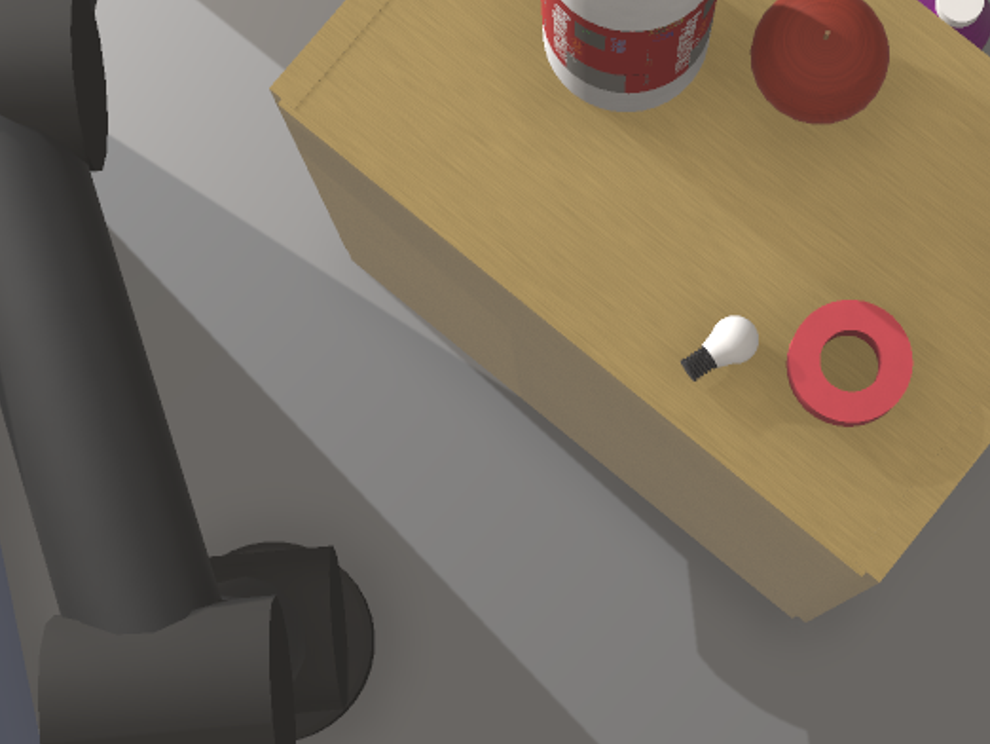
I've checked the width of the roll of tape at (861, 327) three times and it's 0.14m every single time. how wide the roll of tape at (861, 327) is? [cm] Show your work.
Actual size = 14.0 cm (from the question)
There's nothing to calculate: the width is 14.0 cm.
